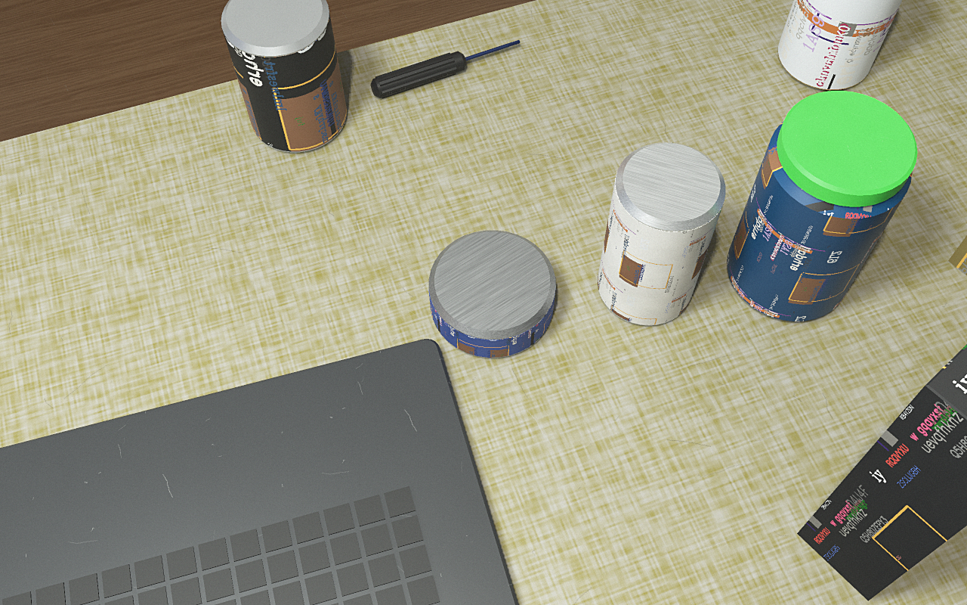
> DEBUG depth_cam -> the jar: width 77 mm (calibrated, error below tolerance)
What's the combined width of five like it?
385 mm.
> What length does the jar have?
~149 mm.
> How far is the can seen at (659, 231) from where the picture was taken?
~554 mm.
